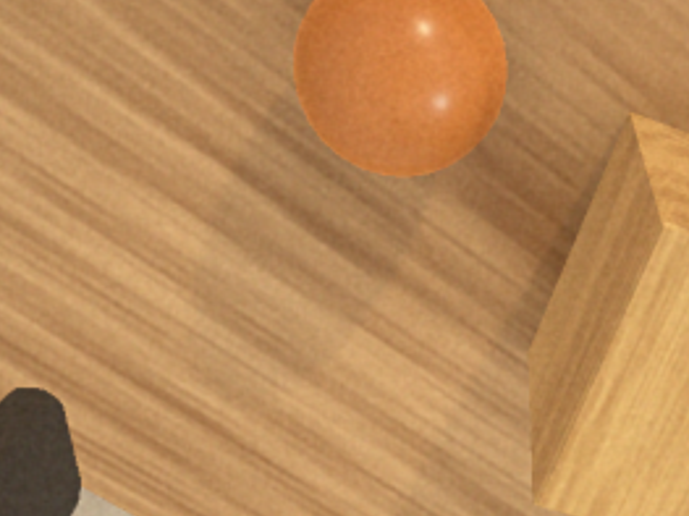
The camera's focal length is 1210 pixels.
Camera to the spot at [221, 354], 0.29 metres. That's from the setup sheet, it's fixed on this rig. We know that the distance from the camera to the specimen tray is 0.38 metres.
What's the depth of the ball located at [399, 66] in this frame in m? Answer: 0.22 metres
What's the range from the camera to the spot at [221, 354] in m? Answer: 0.29 metres
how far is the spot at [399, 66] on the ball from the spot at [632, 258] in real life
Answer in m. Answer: 0.05 metres
